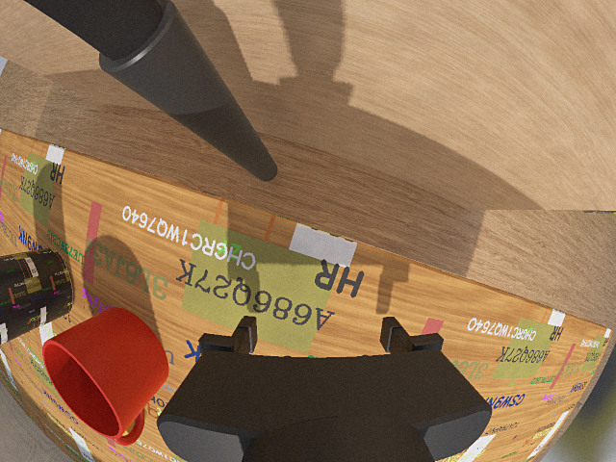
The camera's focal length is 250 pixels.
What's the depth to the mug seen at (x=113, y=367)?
~10.7 cm
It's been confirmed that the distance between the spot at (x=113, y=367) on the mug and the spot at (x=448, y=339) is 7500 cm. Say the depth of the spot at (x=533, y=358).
~17.1 cm
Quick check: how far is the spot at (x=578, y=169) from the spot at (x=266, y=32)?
~61.1 cm
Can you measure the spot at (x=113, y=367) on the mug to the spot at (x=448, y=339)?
Roughly 25.1 cm. The 7500 cm figure must have the wrong number or unit.
